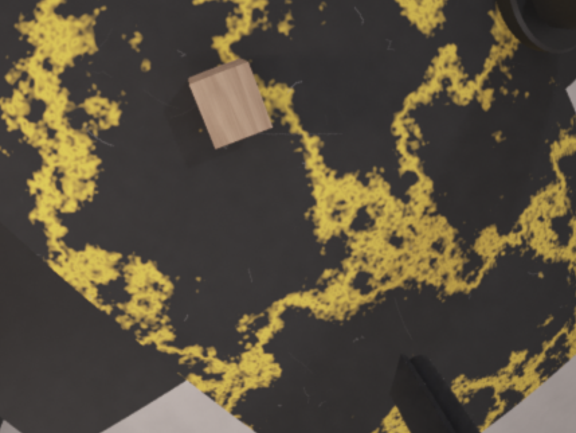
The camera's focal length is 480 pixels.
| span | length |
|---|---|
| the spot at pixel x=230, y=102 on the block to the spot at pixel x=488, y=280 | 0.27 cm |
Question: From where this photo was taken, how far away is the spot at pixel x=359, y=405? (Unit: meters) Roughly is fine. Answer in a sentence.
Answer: The depth is 0.41 m.

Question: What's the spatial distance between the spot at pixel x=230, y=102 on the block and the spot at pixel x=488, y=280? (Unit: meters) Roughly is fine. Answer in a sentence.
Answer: About 0.27 m, going by the photo. Is 0.27 cm a typo?

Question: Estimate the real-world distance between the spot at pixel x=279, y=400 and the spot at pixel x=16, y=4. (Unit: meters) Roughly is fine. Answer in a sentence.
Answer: It comes to 0.36 m.

